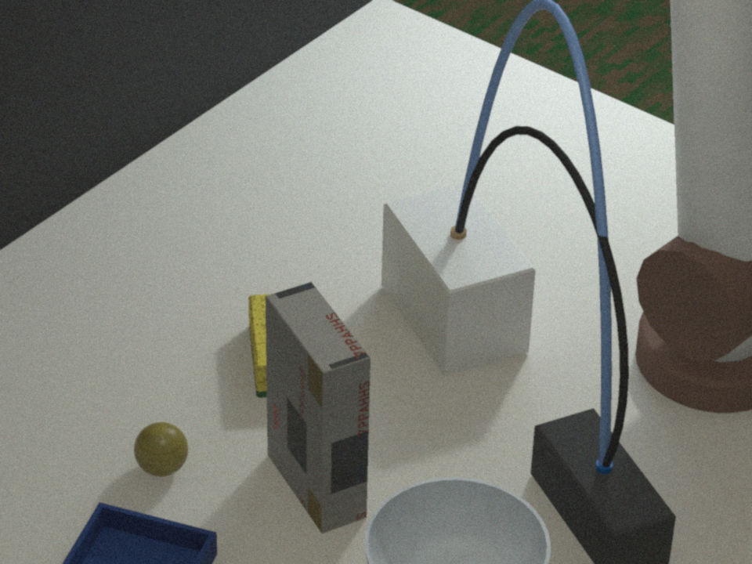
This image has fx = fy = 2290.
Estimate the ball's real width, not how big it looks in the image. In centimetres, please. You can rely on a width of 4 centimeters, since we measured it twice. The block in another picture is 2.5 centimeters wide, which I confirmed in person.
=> 4 centimeters.
